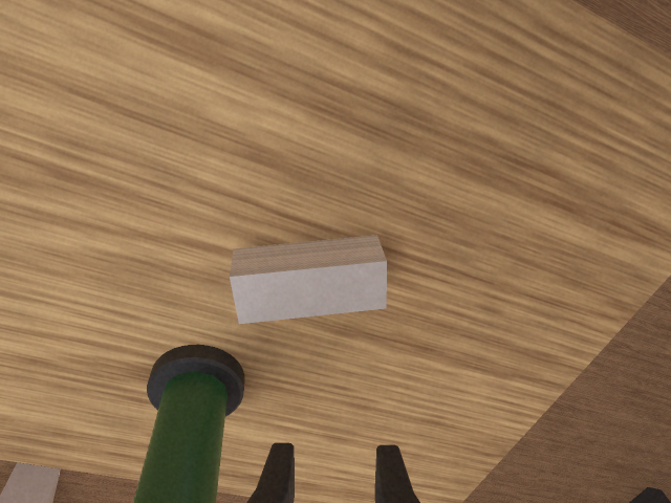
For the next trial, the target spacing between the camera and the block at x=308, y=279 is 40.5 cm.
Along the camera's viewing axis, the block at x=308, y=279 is 36.9 cm out.
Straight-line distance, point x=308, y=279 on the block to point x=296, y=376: 15.4 cm.
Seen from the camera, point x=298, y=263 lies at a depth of 37.2 cm.
